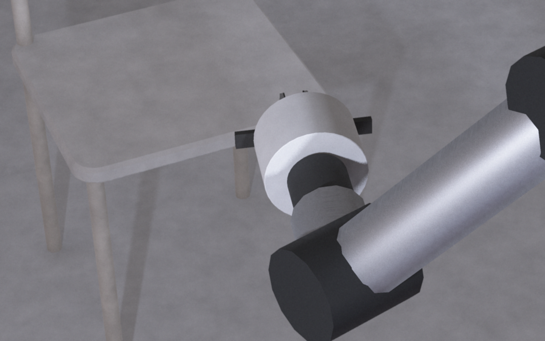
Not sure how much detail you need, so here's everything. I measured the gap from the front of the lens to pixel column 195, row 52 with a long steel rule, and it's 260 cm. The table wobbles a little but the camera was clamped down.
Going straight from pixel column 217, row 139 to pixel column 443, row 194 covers 139 cm.
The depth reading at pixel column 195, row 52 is 260 cm.
